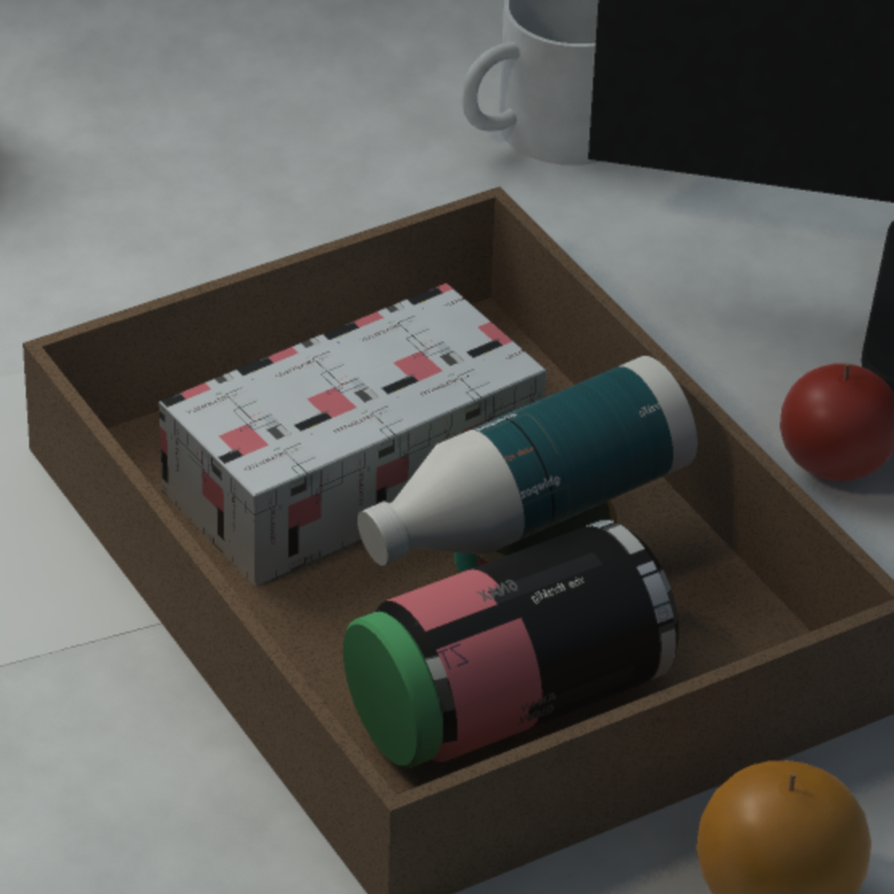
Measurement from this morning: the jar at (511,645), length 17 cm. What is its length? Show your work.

True size = 17.0 cm (your figure)
There's nothing to calculate: the length is 17.0 cm.
